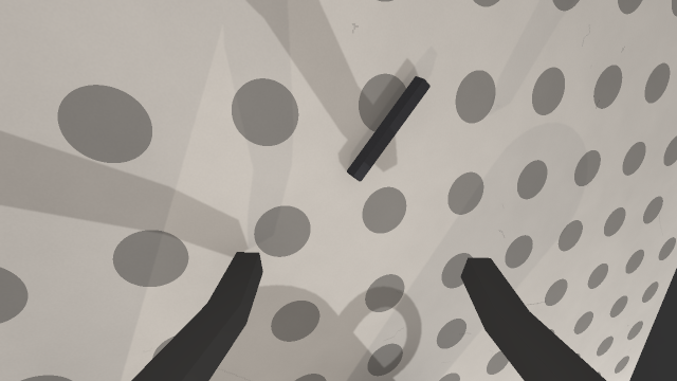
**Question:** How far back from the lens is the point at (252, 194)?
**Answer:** 114 mm.

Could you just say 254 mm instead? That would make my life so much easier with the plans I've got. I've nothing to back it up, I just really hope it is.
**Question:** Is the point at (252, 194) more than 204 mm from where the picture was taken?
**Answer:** No.

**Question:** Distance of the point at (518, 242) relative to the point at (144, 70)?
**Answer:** 226 mm.

